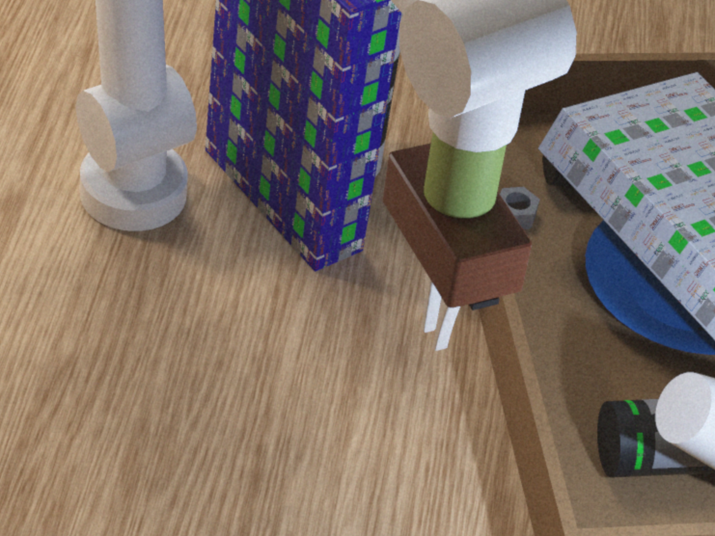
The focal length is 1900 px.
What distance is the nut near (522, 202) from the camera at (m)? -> 1.88 m
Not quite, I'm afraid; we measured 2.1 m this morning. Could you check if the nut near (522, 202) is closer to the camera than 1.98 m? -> no
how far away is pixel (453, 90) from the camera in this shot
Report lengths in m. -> 1.35 m
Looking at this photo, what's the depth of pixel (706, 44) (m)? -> 2.35 m
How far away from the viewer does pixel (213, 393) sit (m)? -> 1.88 m
